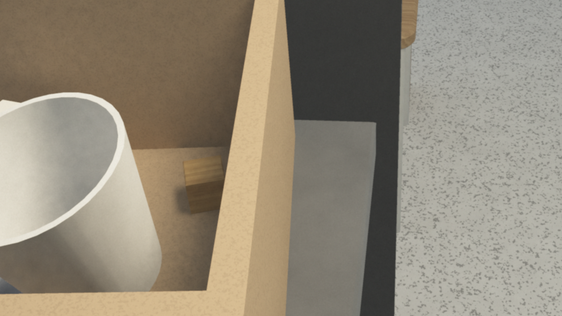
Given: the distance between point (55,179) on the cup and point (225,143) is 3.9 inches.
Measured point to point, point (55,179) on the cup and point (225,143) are 3.9 inches apart.
